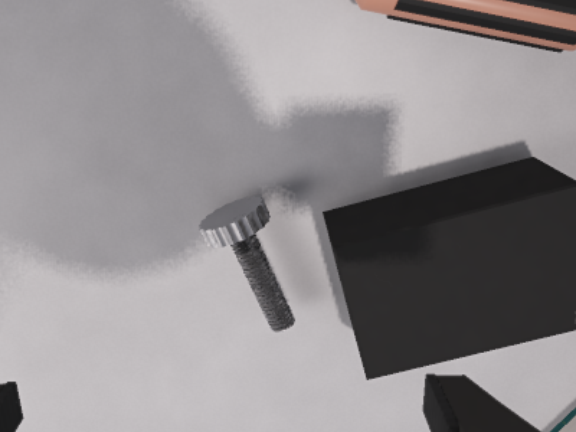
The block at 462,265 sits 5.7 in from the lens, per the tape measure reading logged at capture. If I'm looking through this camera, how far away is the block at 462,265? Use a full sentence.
The scene depth at the block at 462,265 is 5.7 in.

